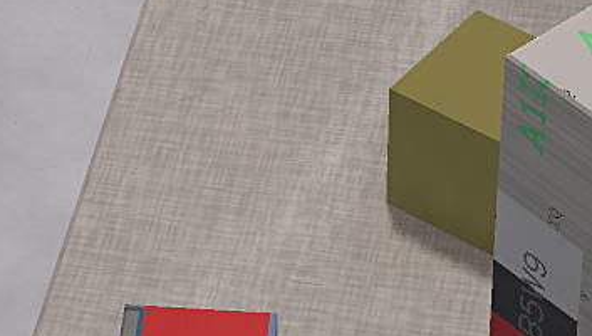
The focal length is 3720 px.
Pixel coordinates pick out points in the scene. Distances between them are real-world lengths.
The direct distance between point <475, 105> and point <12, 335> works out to 1202 millimetres.
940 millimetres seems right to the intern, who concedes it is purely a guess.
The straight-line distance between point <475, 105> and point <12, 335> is 1202 millimetres.
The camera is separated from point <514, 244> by 814 millimetres.
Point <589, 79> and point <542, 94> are 10 millimetres apart.
